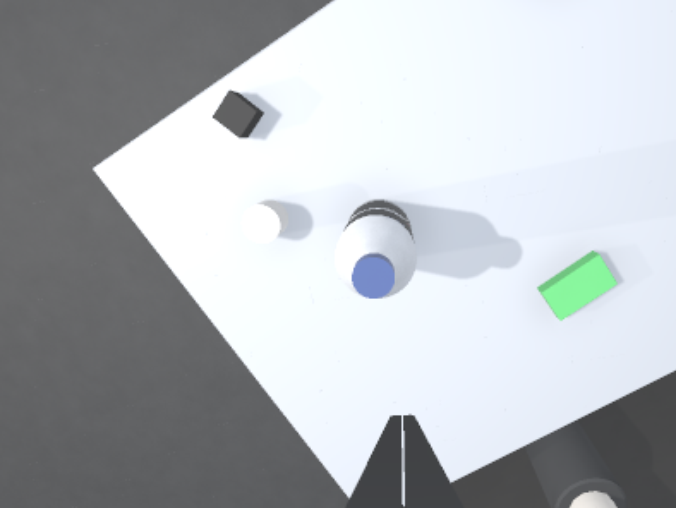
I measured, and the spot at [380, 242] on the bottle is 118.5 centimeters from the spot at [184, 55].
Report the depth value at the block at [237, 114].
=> 58.6 centimeters
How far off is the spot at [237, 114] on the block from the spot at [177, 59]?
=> 97.2 centimeters
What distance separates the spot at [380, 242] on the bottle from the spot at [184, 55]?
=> 118.5 centimeters
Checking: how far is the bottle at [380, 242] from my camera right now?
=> 45 centimeters
